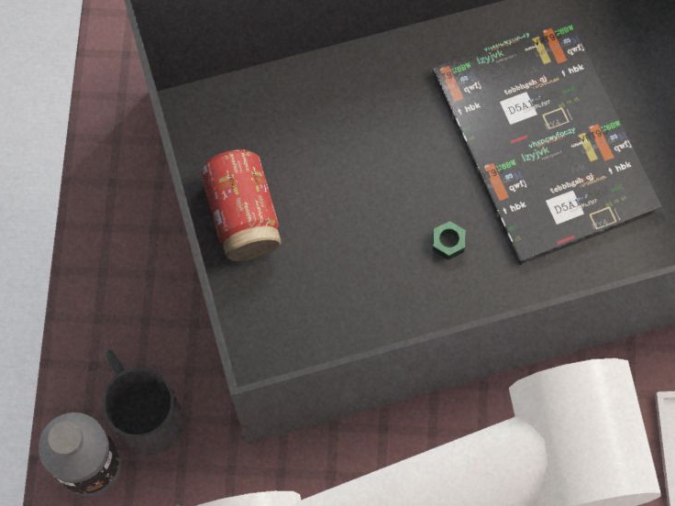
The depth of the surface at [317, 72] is 164cm.
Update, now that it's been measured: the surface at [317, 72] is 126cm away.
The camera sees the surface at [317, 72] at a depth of 126cm.
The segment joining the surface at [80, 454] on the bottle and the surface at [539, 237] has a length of 39cm.
